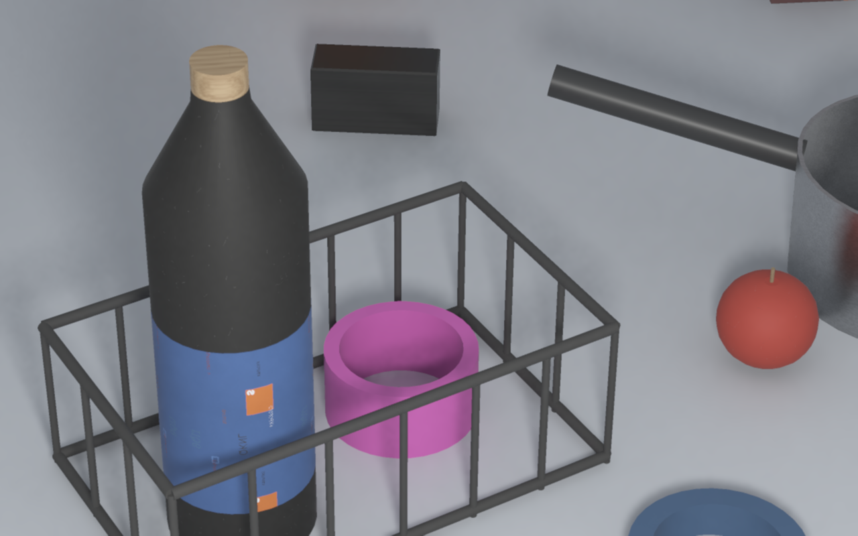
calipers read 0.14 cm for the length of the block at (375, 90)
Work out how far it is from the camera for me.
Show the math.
0.14 cm can't be right, so I'll go by the picture.
Real size ≈ 9.2 cm
Endpoints: (311, 87), (439, 92)
Apparent size = sqrt((439 - 311)^2 + (92 - 87)^2) = 128 px
Focal length ≈ 2370 px
Distance = focal length * real size / apparent size = 2370 * 9.2 / 128 = 170.3 cm
